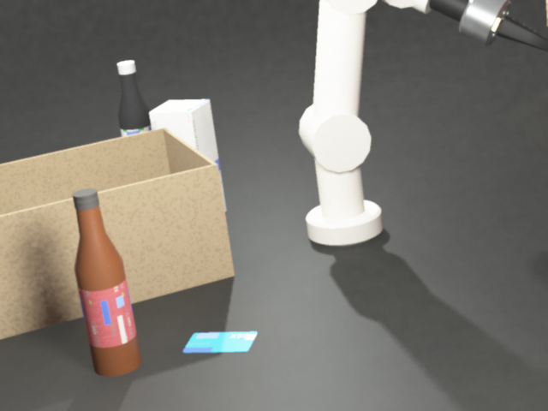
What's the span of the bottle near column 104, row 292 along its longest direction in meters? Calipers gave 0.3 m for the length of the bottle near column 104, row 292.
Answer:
0.3 m
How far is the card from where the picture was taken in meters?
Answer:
Approx. 1.9 m
